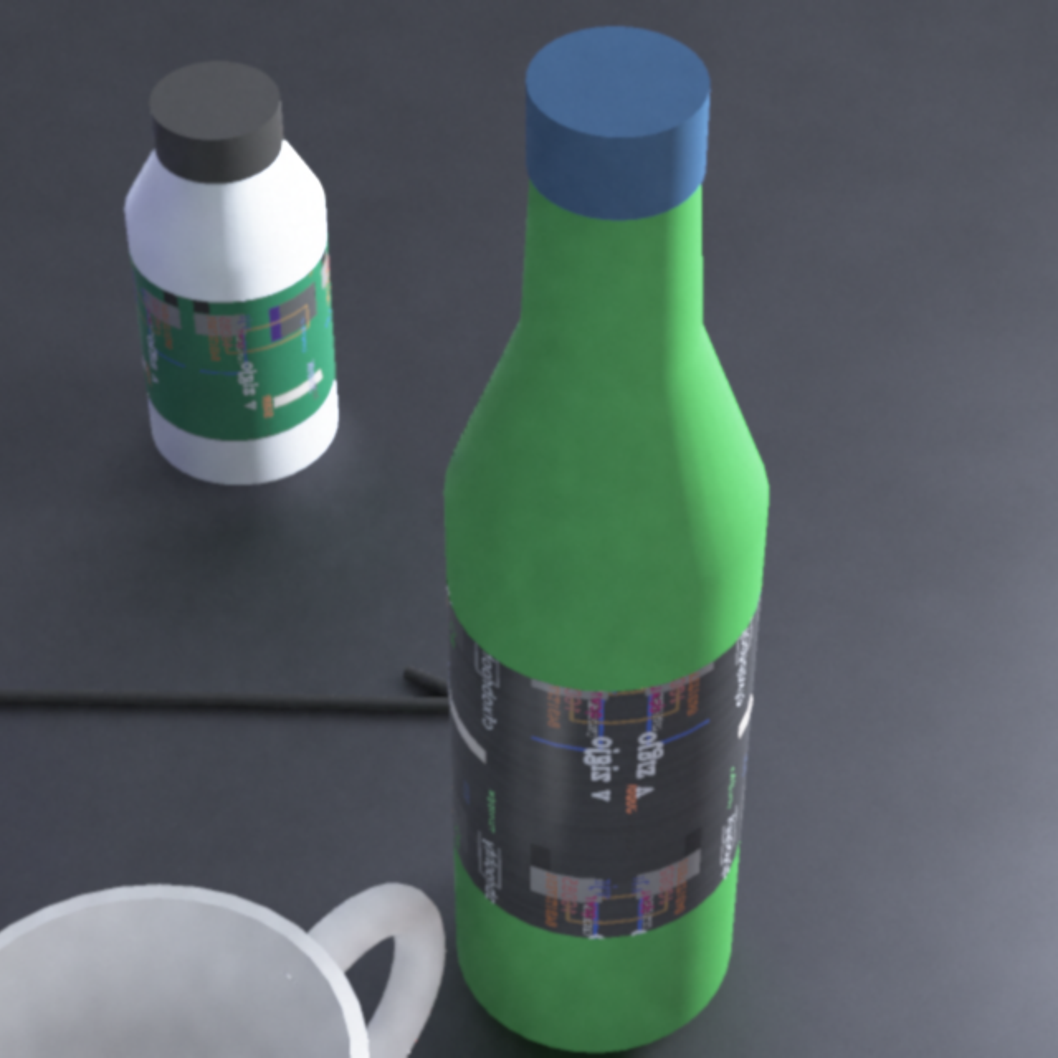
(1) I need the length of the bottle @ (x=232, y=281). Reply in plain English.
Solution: Roughly 10.8 centimeters.
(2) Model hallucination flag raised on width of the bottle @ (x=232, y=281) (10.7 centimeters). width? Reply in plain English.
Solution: Close to 4.6 centimeters.
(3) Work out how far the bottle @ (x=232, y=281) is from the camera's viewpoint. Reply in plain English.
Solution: Close to 68.7 centimeters.
